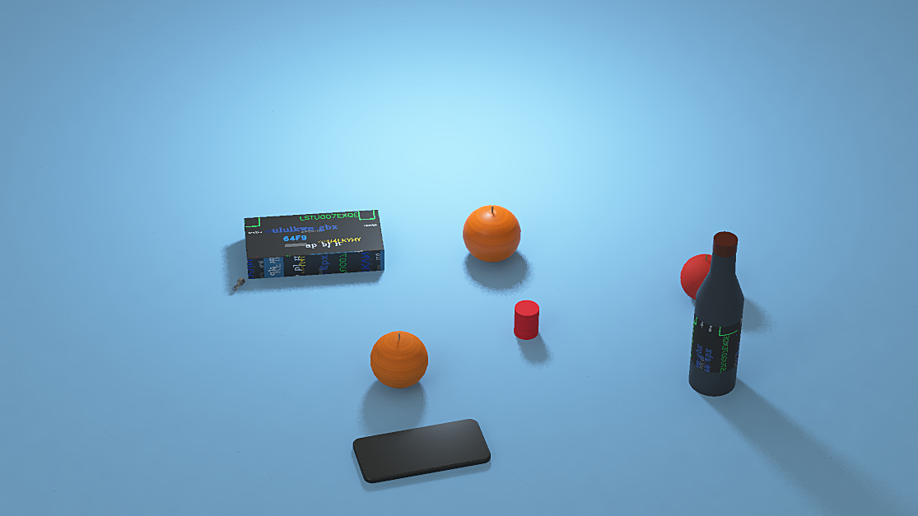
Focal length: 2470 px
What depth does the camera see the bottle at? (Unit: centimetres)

Roughly 307 cm.

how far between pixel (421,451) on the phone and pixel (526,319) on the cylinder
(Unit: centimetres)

Roughly 26 cm.

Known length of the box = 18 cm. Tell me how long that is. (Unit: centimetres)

18 cm.

